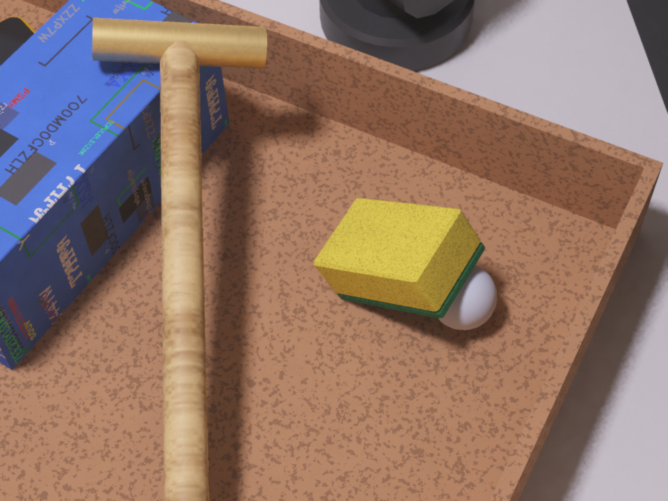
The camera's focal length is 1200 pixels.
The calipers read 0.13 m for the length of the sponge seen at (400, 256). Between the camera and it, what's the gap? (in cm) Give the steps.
Physical size ~ 13.0 cm (your figure)
Edge pixels: (327, 240), (473, 268)
Size in pixels = sqrt((473 - 327)**2 + (268 - 240)**2) = 149 px
Depth = focal length * physical size / size in pixels = 1200 * 13.0 / 149 = 104.7 cm
